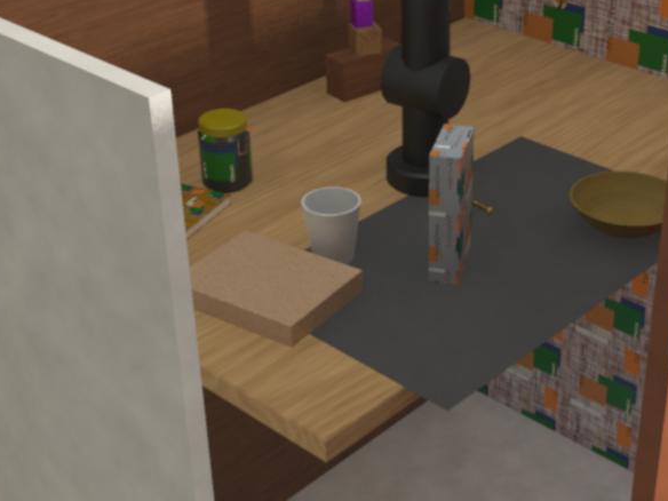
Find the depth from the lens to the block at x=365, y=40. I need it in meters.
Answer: Roughly 1.96 m.
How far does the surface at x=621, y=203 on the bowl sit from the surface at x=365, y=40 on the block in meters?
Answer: ~0.52 m
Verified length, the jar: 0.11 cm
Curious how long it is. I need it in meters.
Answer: That 0.11 cm doesn't fit this picture. I'd estimate 0.11 m.
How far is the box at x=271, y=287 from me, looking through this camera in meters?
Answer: Around 1.45 m.
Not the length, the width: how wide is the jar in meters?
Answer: Around 0.07 m, I'd say.
